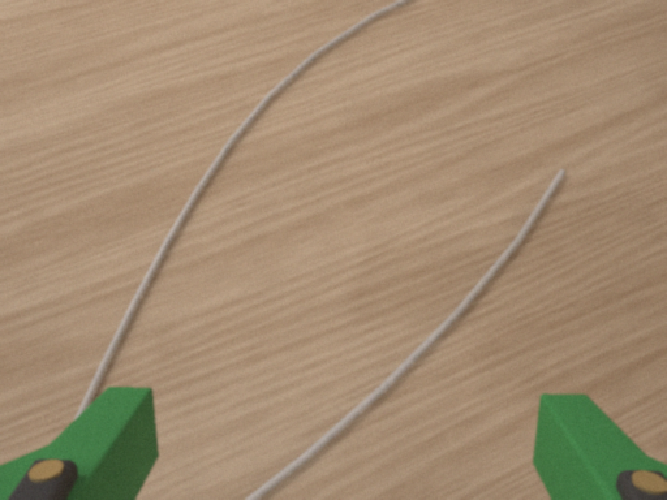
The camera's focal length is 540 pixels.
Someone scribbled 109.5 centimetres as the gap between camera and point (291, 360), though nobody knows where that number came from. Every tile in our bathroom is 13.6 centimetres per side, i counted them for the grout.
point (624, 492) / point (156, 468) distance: 16.3 centimetres
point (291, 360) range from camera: 21.3 centimetres
